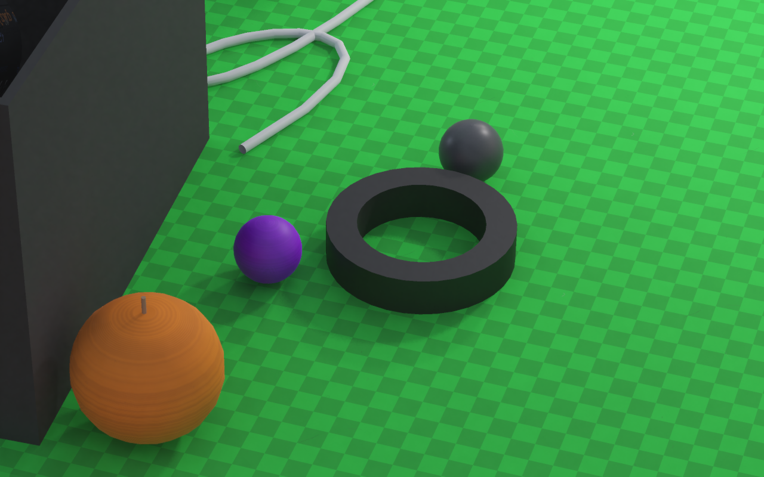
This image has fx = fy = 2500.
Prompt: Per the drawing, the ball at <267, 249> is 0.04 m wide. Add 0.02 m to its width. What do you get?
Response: It works out to 0.06 m.

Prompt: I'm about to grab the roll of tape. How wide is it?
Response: 0.11 m wide.

